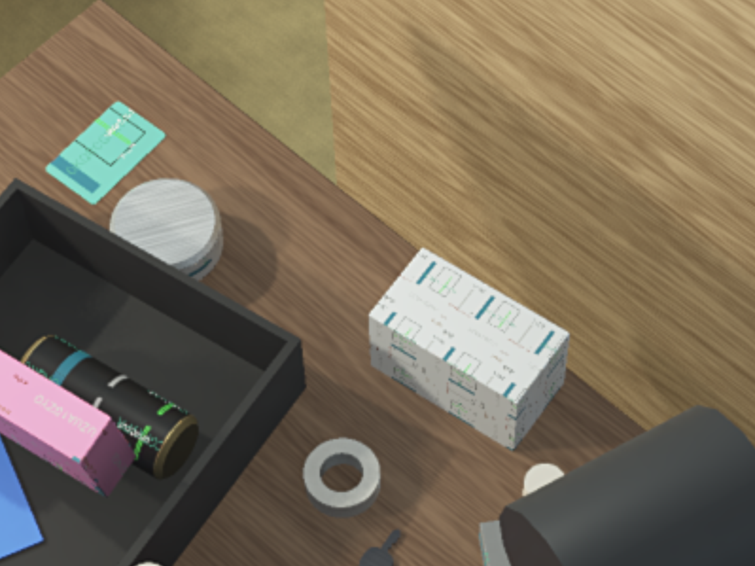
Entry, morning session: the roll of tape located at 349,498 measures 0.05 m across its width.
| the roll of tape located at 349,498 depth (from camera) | 1.4 m |
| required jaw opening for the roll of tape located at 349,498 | 0.05 m |
